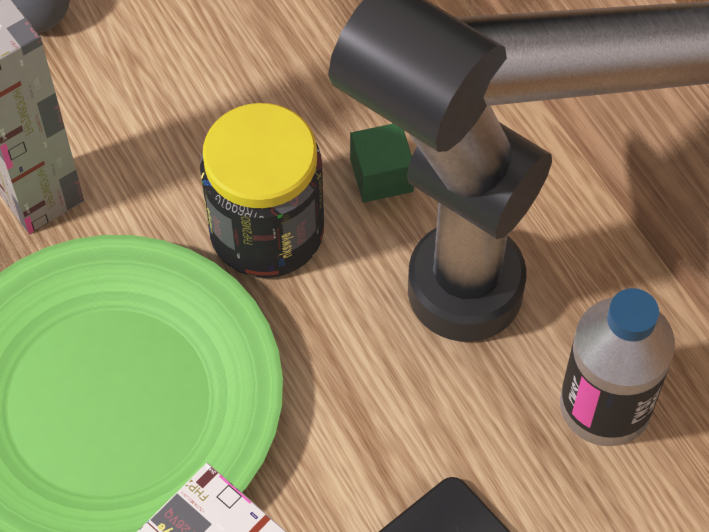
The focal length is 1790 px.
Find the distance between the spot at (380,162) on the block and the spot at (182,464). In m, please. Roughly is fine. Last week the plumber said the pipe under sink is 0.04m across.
Roughly 0.25m

